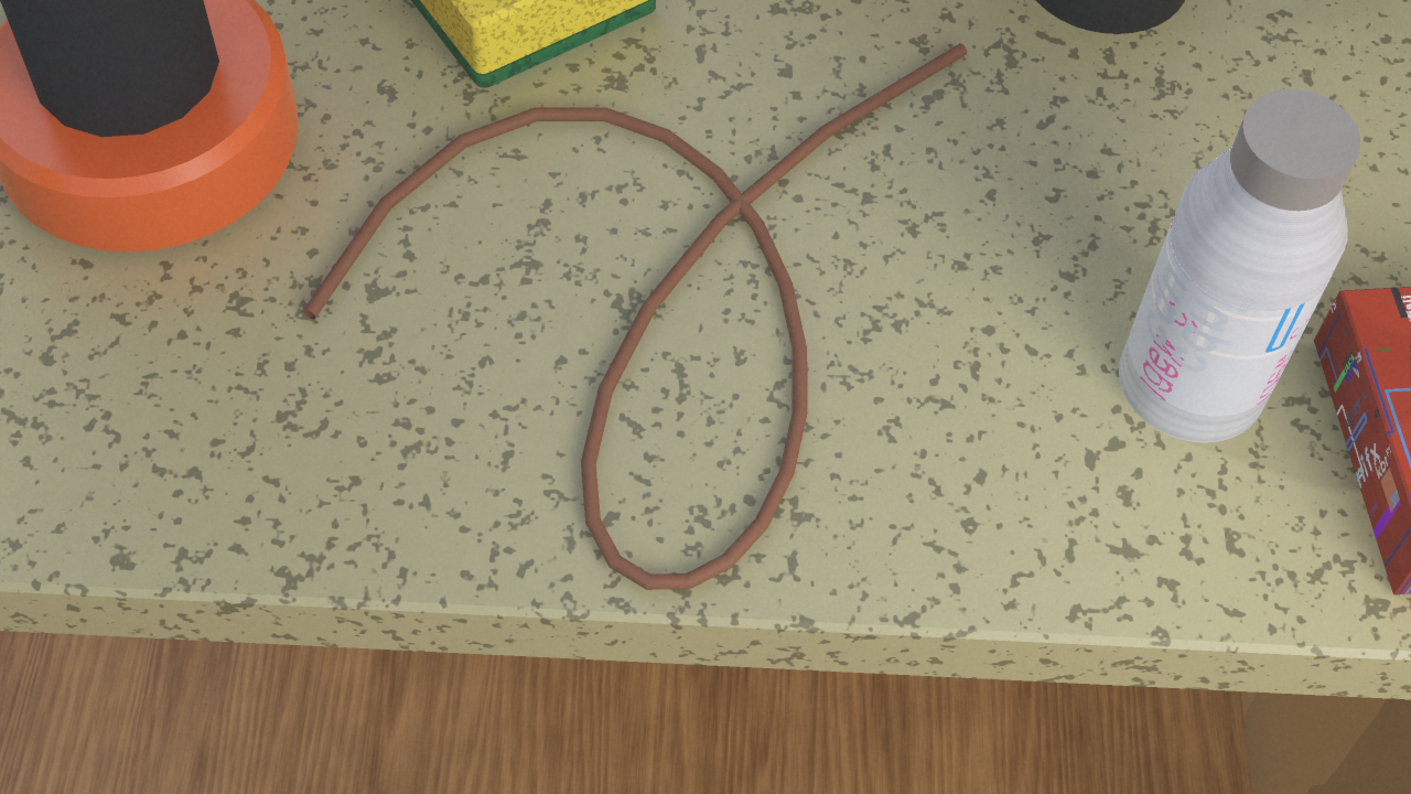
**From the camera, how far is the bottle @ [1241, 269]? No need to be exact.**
~51 cm

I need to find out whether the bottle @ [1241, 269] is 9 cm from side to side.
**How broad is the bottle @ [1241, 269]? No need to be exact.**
~4 cm

